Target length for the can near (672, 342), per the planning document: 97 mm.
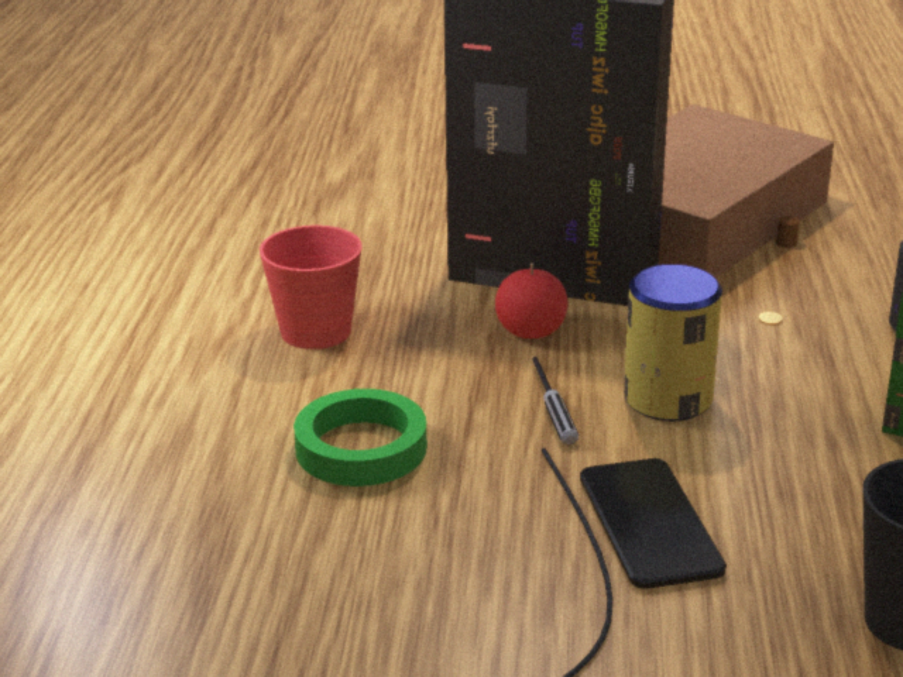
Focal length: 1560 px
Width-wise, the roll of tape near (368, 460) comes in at 102 mm.
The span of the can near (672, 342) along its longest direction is 126 mm.
